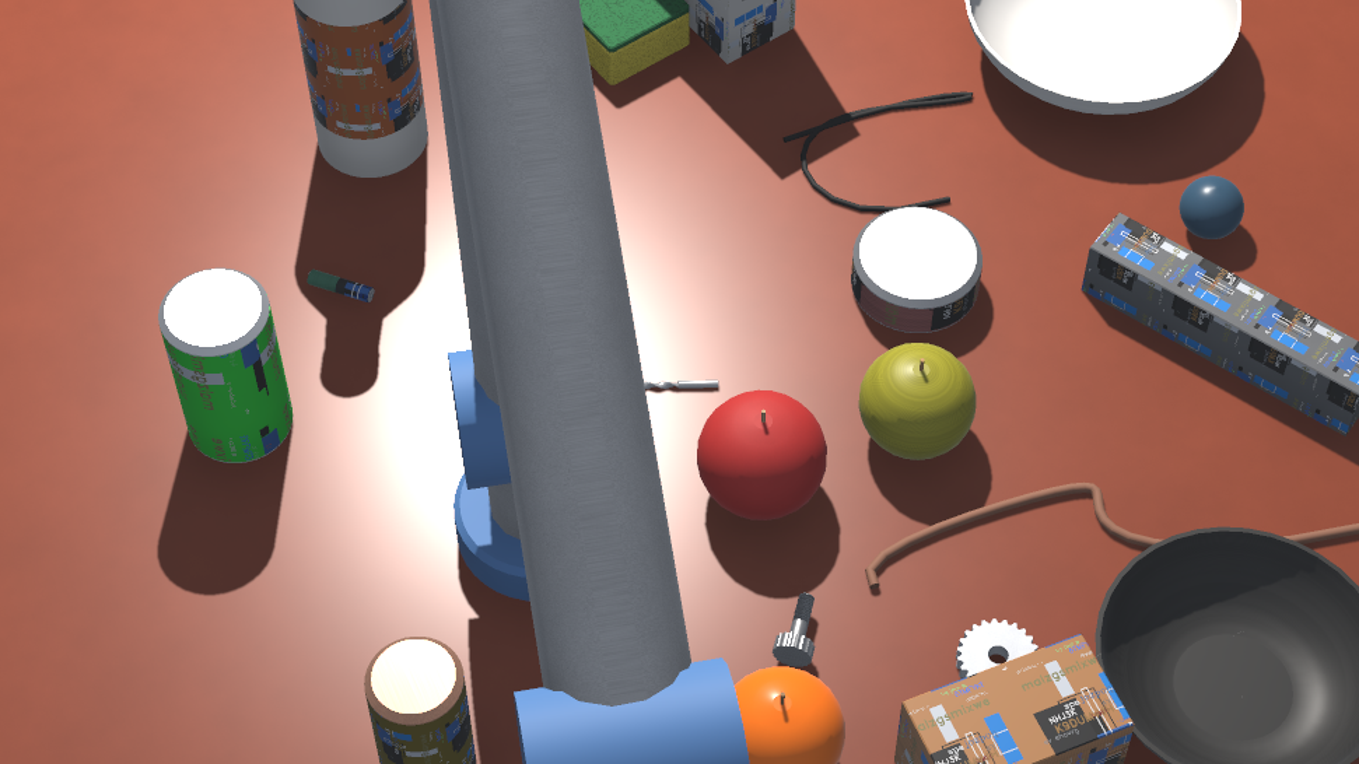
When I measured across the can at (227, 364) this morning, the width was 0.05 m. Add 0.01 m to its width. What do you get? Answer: 0.06 m
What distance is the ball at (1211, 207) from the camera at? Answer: 1.3 m
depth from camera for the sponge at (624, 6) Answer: 1.38 m
